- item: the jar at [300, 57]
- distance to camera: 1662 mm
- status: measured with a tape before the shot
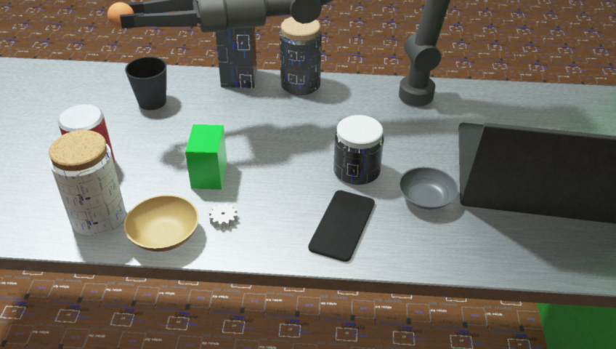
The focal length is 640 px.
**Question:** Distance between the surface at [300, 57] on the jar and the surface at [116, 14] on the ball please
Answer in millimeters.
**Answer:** About 485 mm

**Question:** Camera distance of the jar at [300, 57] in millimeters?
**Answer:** 1662 mm

